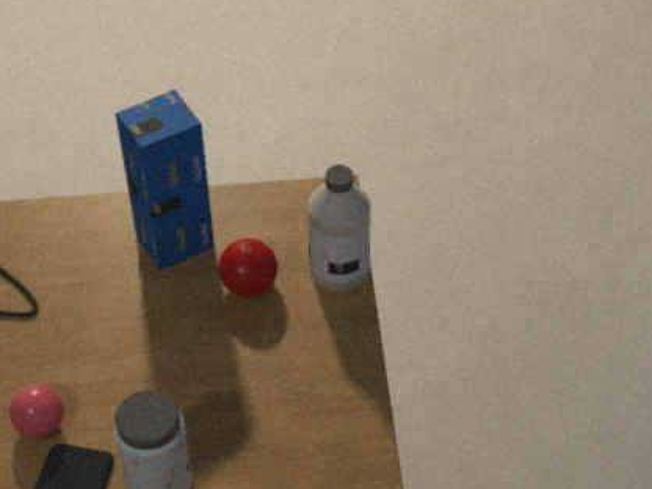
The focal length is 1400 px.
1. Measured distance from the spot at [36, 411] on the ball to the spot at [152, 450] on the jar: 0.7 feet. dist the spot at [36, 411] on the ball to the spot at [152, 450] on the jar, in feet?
0.7 feet
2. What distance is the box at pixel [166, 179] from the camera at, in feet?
About 6.3 feet
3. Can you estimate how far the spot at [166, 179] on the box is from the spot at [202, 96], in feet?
About 5.4 feet
